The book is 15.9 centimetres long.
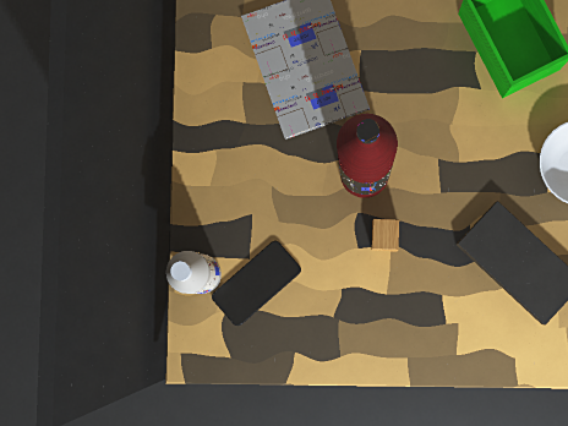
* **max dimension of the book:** 15.9 centimetres
